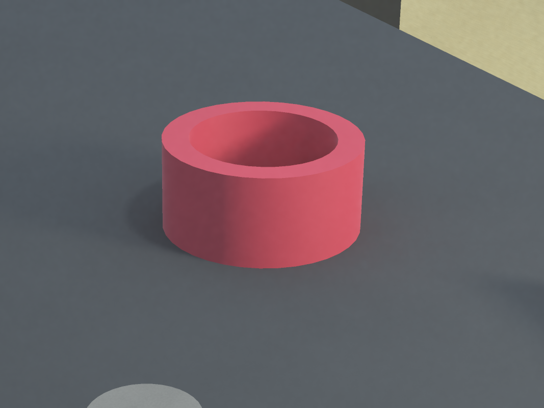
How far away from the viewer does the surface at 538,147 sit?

approx. 827 millimeters

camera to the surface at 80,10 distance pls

approx. 1055 millimeters

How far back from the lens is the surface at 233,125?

approx. 737 millimeters

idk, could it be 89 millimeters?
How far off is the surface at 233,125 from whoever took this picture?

approx. 737 millimeters

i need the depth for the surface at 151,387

approx. 531 millimeters

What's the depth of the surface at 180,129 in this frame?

approx. 709 millimeters

